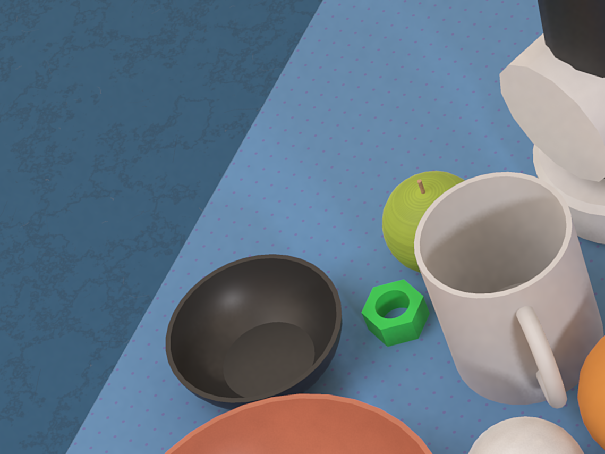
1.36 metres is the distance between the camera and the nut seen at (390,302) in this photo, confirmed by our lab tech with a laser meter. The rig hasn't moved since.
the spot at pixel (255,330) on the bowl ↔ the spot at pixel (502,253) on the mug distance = 0.16 metres
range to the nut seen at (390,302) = 1.36 metres
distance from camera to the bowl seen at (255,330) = 1.38 metres
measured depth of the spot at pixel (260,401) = 1.27 metres
